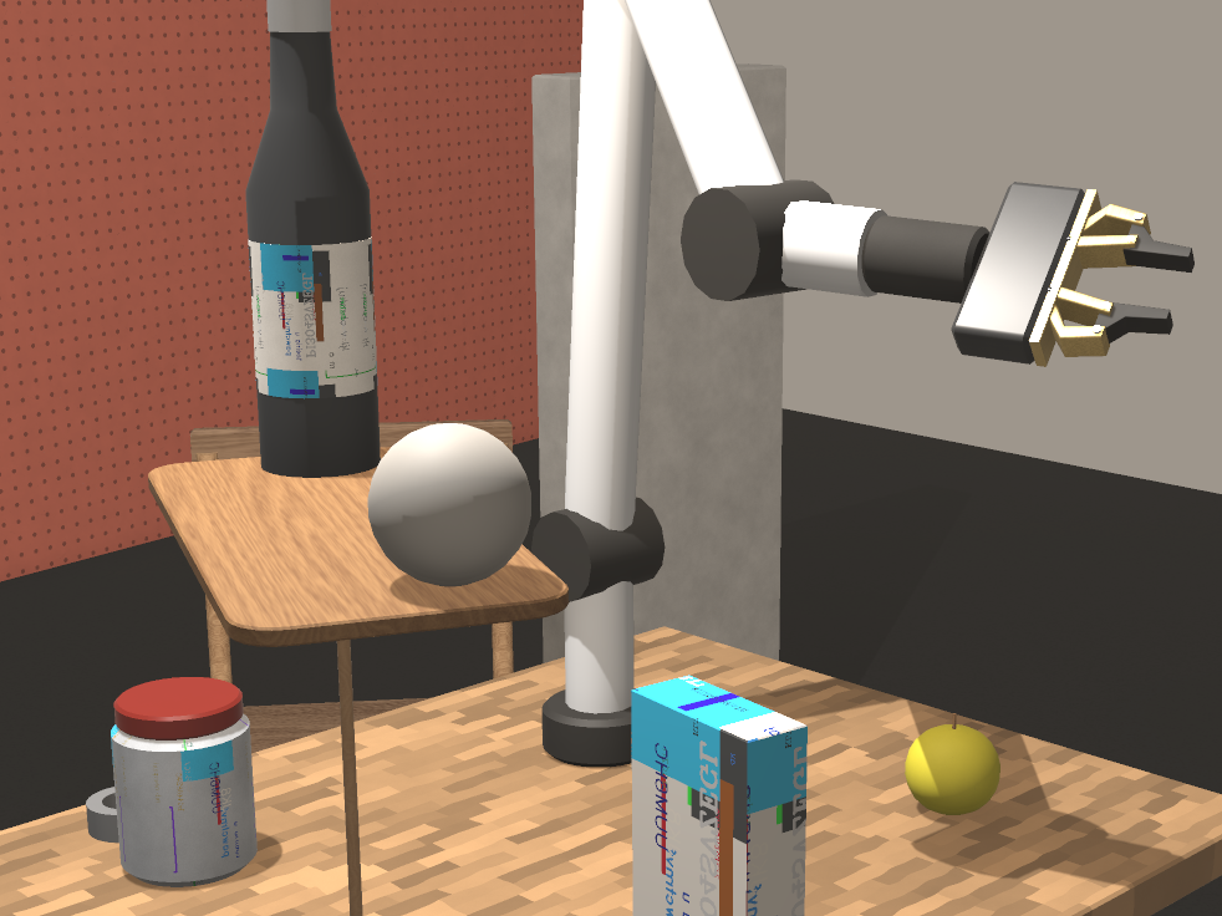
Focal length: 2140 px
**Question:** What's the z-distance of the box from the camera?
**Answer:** Around 1065 mm.

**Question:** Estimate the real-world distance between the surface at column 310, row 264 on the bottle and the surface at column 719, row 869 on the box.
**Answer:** Around 358 mm.

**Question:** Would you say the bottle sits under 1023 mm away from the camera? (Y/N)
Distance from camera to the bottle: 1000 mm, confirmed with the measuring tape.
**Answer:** Y.

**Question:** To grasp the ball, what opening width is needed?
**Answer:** Around 63 mm.

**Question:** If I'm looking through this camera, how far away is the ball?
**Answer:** Around 817 mm.

